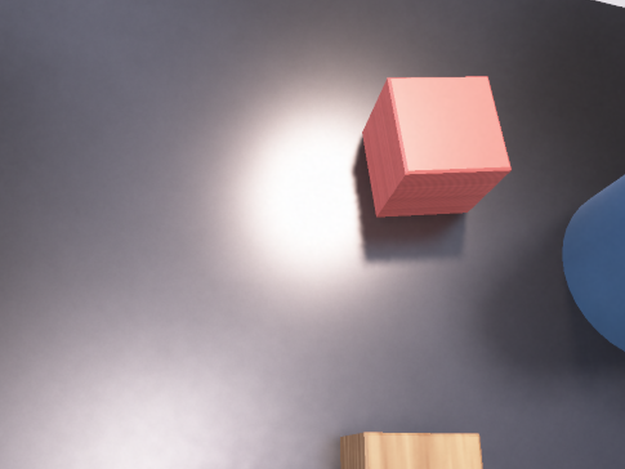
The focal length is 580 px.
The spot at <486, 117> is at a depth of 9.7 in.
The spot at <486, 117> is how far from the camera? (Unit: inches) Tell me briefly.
Depth: 9.7 in.

